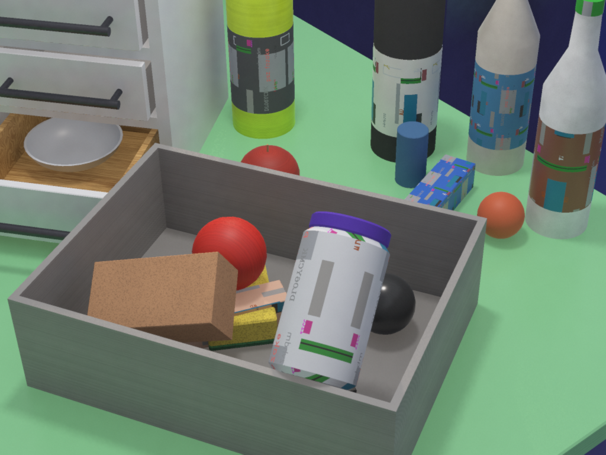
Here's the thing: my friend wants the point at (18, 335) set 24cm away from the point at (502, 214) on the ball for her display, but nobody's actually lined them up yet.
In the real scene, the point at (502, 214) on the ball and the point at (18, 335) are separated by 56.9cm, point to point.
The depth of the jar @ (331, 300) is 98.9cm.
